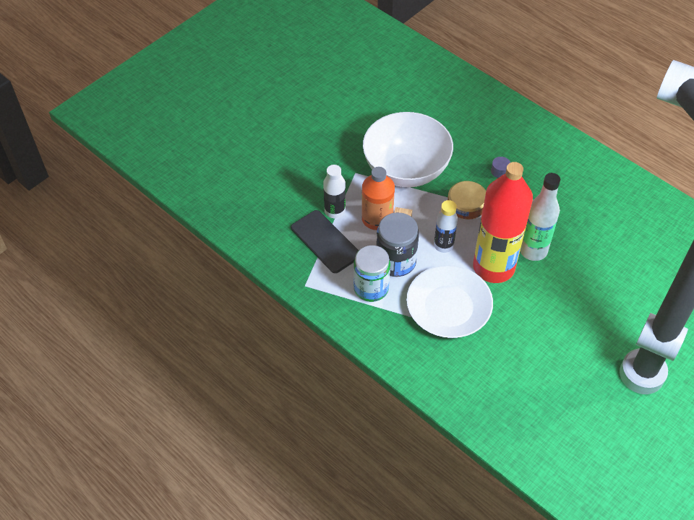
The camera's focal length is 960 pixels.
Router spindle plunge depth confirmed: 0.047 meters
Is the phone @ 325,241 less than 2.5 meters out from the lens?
Yes

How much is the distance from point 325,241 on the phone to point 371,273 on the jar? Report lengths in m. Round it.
0.2 meters

